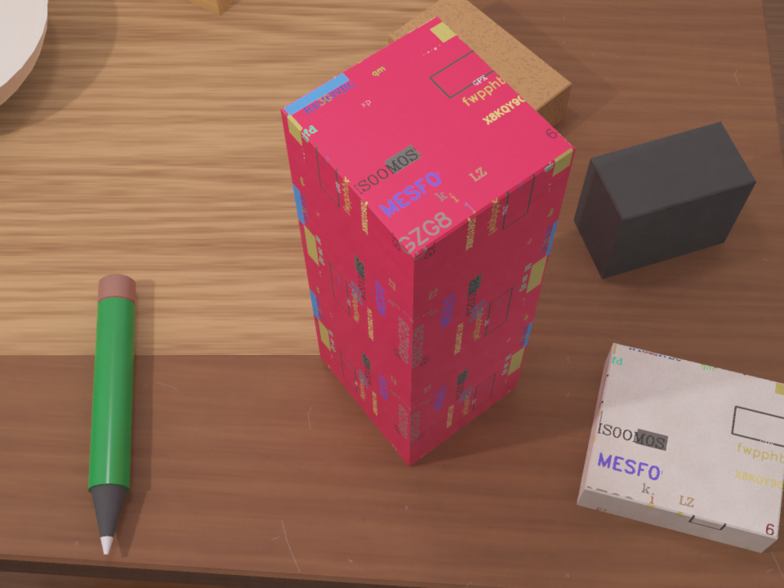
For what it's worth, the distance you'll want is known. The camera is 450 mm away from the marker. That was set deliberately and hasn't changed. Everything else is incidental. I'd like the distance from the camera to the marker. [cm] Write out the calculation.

Distance from the camera = 45.0 cm (as stated)
Answer: 45.0 cm
